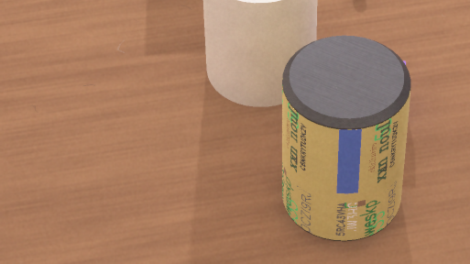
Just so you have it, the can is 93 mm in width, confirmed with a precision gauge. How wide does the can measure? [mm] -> 93 mm
